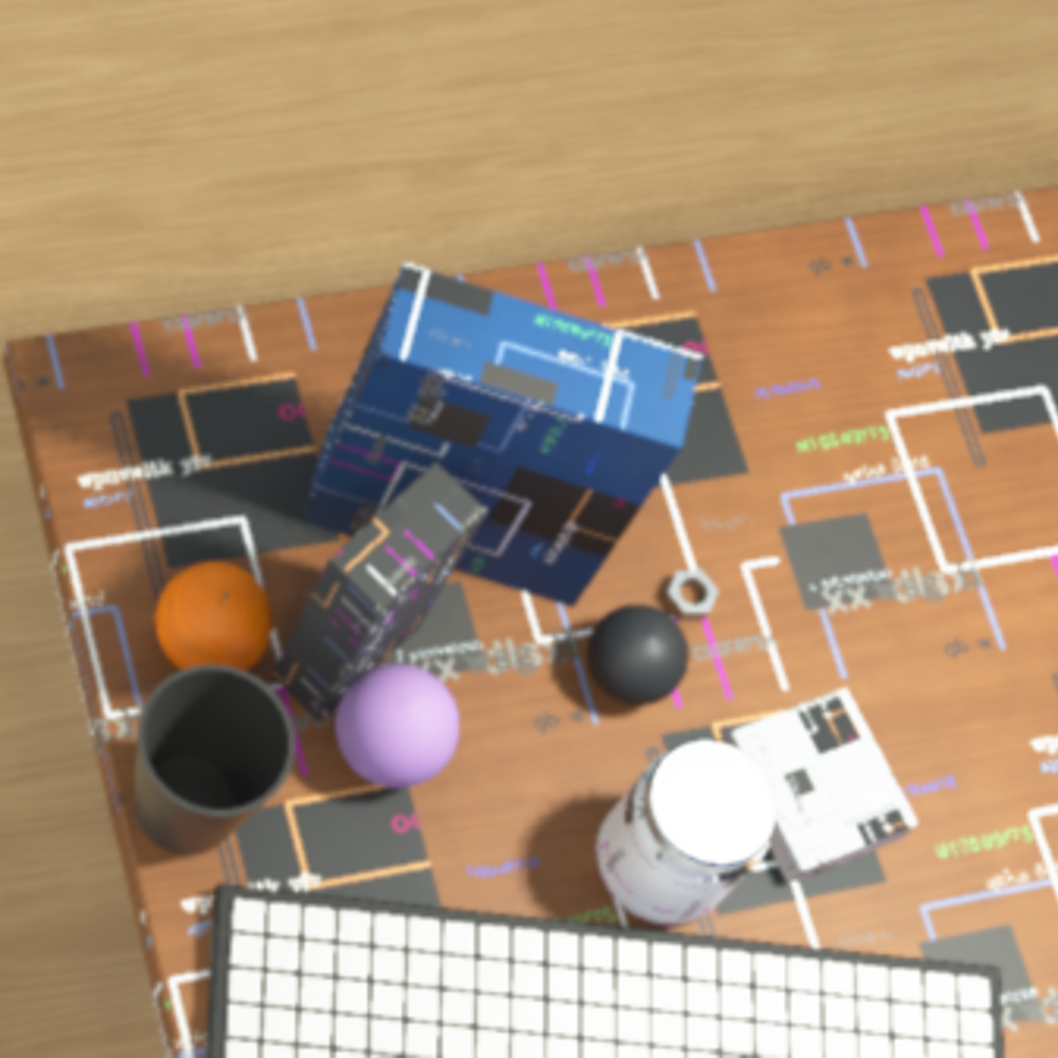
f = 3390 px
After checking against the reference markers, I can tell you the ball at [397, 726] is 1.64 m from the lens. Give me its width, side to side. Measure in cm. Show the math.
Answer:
Depth = 164.0 cm (as stated)
Opposite edges: (343, 698), (450, 751)
Size in pixels = sqrt((450 - 343)^2 + (751 - 698)^2) = 119 px
True size = depth * size in pixels / focal length = 164.0 * 119 / 3390 = 5.8 cm
